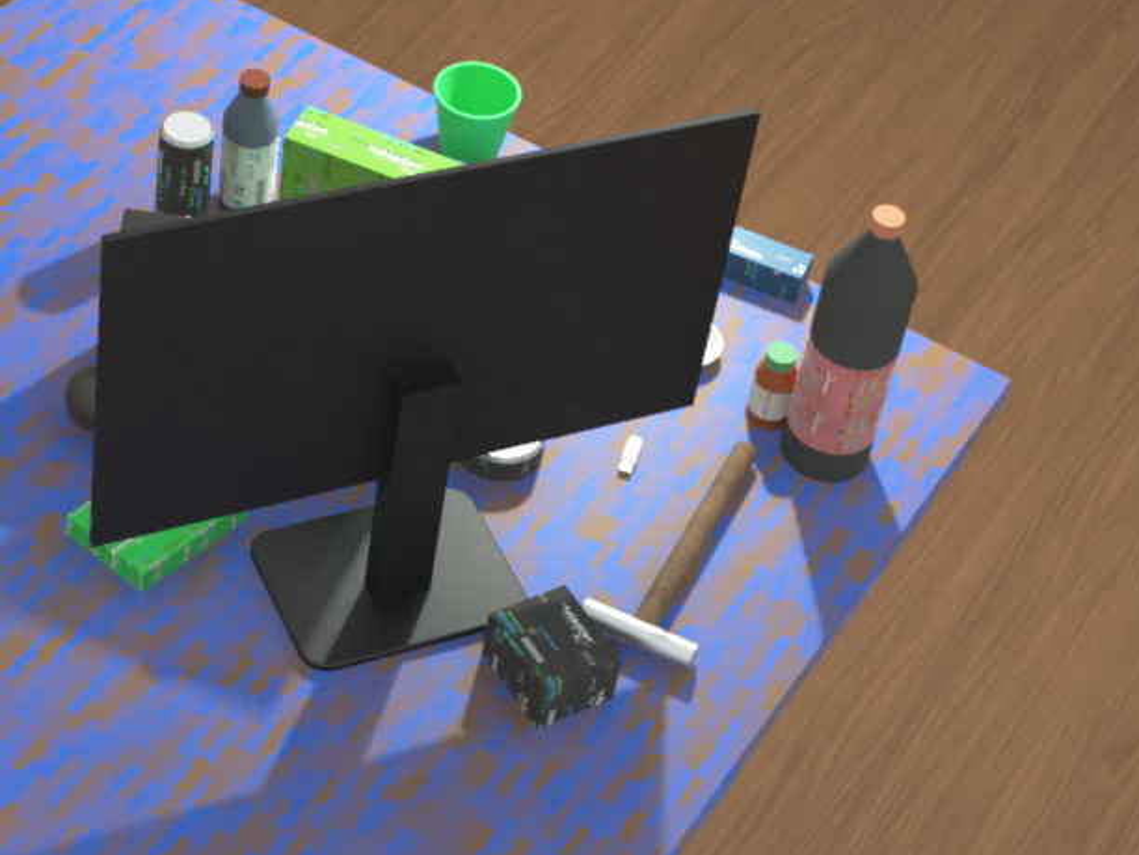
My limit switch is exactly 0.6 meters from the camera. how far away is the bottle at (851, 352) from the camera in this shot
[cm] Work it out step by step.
Real span ≈ 8.5 cm
Endpoints: (809, 330), (897, 355)
Apparent span = √((897 - 809)² + (355 - 330)²) = 91 px
Focal length ≈ 3170 px
Distance from the camera = focal length · real span / apparent span = 3170 · 8.5 / 91 = 296.1 cm
